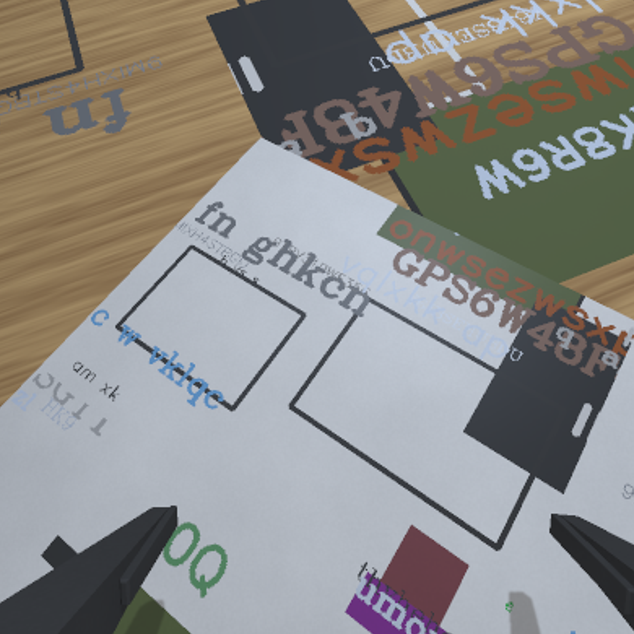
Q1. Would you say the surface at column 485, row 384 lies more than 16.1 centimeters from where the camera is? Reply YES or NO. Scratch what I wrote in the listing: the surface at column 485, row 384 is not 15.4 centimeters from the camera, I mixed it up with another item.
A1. NO.

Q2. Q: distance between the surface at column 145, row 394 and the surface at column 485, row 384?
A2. About 10.3 centimeters.

